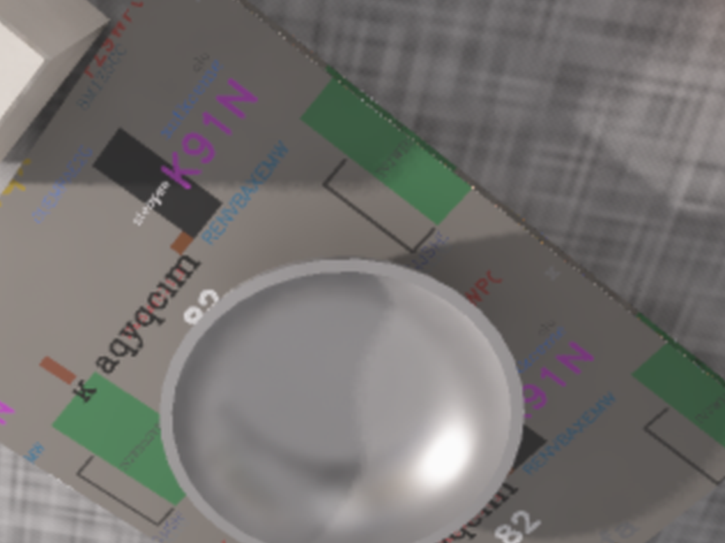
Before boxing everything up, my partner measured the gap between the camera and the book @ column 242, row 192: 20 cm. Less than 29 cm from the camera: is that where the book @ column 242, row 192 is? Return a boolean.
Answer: True
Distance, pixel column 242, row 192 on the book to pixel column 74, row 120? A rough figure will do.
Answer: ~4 cm
